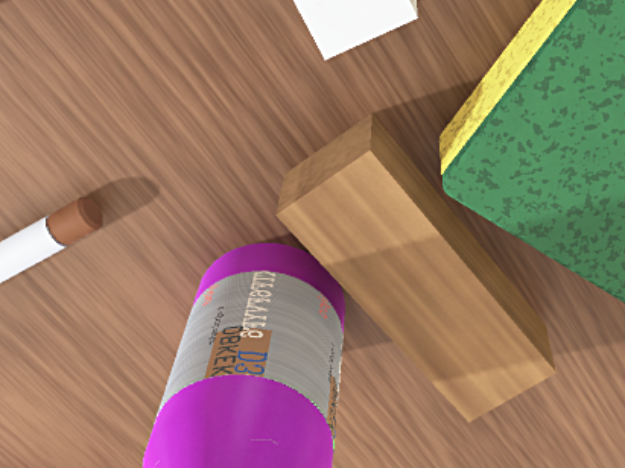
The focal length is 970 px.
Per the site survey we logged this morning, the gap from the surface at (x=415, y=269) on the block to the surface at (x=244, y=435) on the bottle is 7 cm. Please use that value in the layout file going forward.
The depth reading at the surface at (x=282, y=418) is 22.9 cm.
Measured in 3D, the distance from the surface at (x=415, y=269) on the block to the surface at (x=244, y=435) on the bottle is 7 cm.
